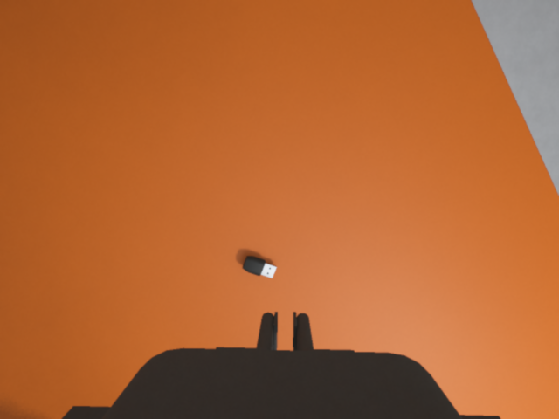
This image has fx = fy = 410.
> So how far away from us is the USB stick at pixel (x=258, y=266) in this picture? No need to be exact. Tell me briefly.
About 39 centimetres.
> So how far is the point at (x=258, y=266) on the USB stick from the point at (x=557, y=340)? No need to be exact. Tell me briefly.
I'd say 36 centimetres.
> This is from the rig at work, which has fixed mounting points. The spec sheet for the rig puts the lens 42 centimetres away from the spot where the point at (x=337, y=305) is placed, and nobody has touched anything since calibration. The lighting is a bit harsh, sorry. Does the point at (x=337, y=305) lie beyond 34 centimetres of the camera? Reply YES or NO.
YES
